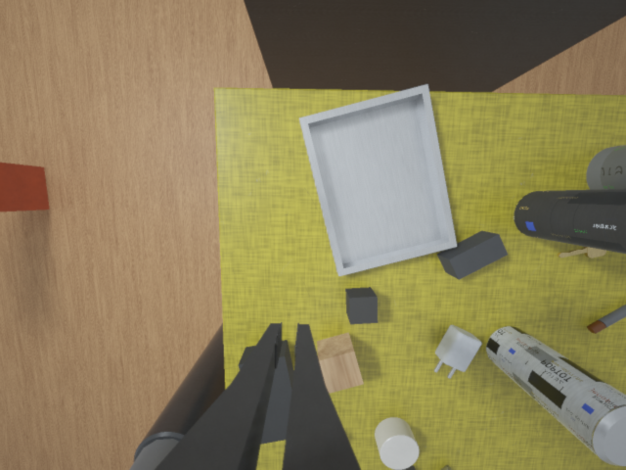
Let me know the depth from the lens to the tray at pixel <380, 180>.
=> 30.2 centimeters
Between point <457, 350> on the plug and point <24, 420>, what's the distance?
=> 201.2 centimeters
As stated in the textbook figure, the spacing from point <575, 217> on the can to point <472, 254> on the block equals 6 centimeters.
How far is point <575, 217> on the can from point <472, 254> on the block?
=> 6 centimeters
